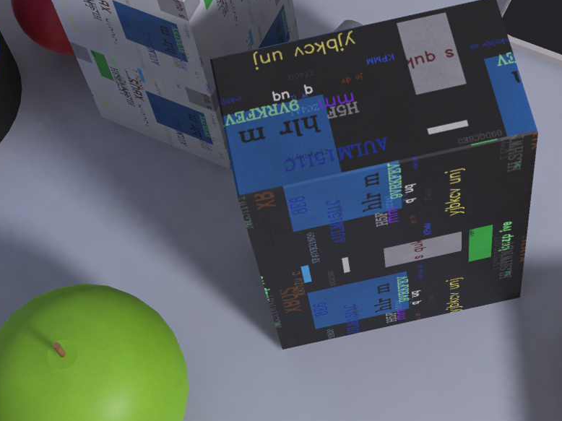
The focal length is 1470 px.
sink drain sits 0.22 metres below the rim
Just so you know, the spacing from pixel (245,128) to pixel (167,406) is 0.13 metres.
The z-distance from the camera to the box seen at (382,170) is 0.52 metres.
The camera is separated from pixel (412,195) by 0.54 metres.
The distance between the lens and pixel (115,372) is 0.58 metres.
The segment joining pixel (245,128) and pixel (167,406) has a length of 0.13 metres.
